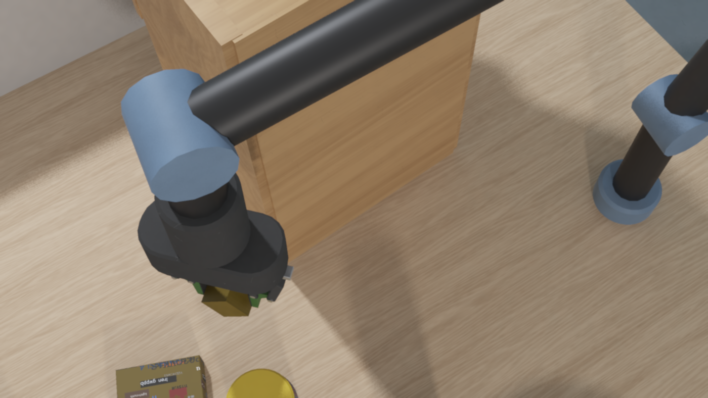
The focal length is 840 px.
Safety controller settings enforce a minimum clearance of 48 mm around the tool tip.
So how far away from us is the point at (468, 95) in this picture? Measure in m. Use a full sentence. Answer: The distance from the camera to the point at (468, 95) is 1.06 m.
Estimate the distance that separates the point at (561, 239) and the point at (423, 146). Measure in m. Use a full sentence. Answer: In the real scene, the point at (561, 239) and the point at (423, 146) are separated by 0.194 m, point to point.
